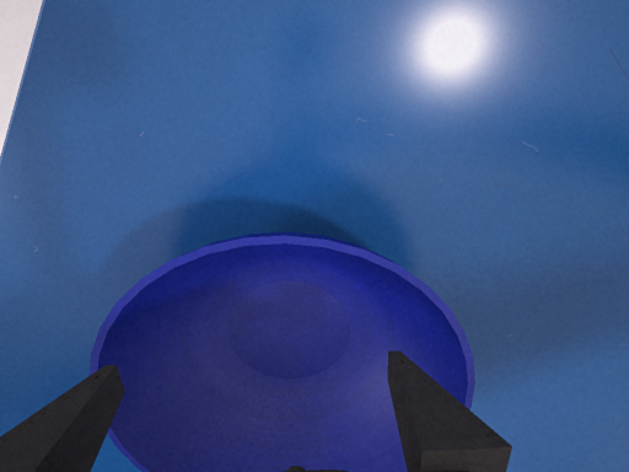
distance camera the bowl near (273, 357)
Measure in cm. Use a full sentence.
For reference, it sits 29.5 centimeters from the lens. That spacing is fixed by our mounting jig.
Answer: The distance between the lens and the bowl near (273, 357) is 29.5 centimeters.
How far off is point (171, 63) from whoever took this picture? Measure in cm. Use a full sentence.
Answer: Seen from the camera, point (171, 63) lies at a depth of 21.1 centimeters.
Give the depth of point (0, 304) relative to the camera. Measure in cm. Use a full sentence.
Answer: The range from the camera to point (0, 304) is 27.6 centimeters.
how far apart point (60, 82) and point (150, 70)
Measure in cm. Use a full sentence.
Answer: A straight line from point (60, 82) to point (150, 70) would be 5.1 centimeters long.
